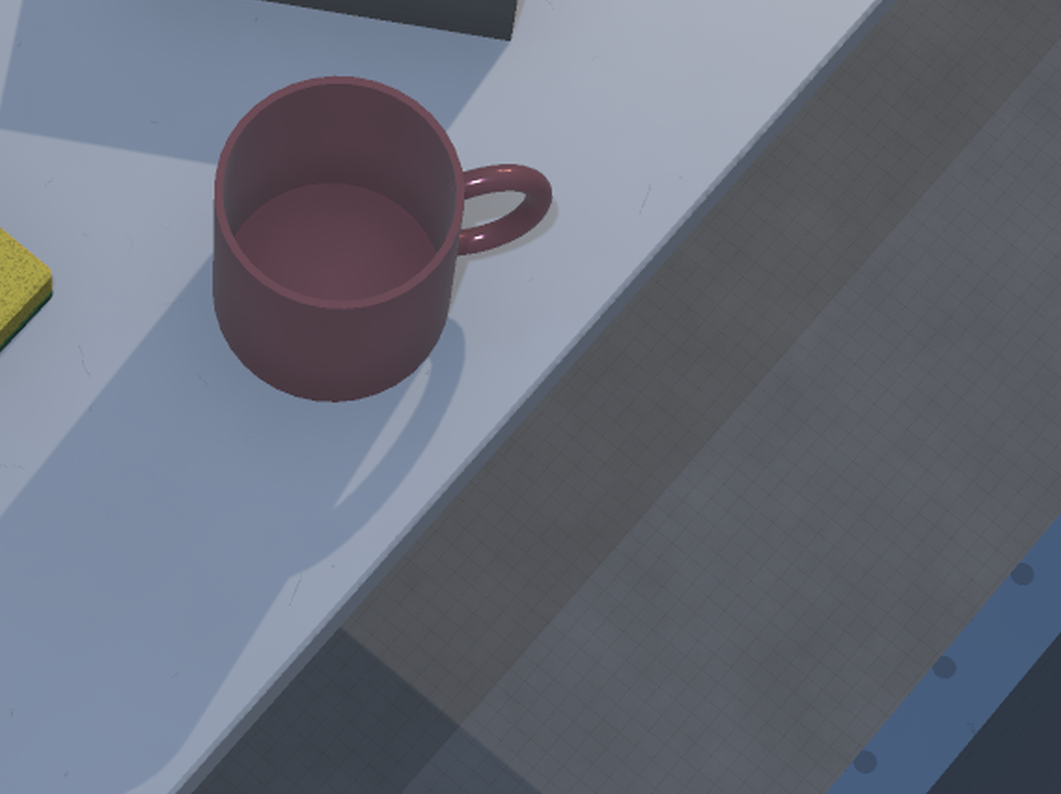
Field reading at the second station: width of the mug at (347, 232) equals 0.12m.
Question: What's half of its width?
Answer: 0.06m

